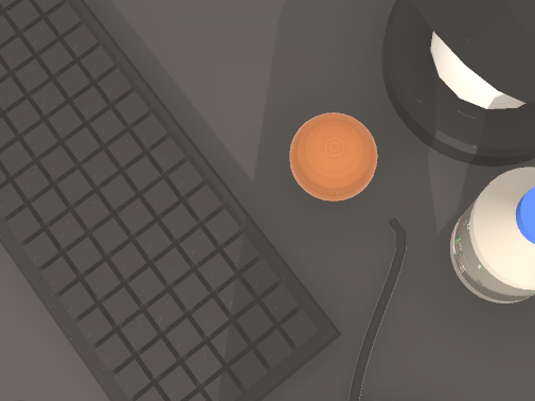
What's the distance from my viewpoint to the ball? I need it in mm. 638
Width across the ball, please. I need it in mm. 52
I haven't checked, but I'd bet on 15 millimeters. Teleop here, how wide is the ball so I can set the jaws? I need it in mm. 52
